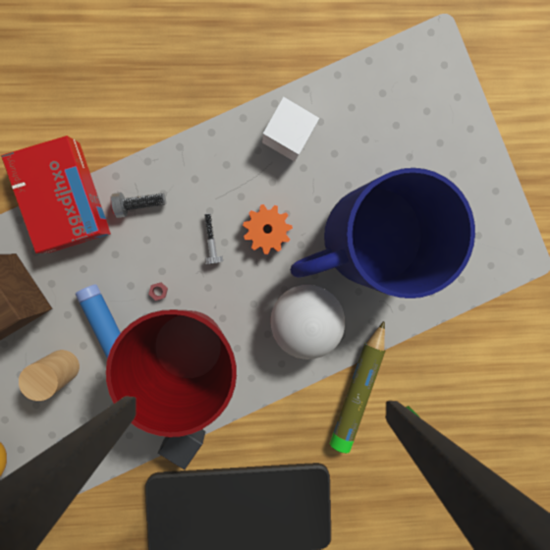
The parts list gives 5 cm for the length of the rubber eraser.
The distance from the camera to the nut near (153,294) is 36 cm.
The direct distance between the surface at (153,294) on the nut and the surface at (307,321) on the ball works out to 13 cm.
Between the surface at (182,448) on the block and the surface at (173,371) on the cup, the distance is 6 cm.
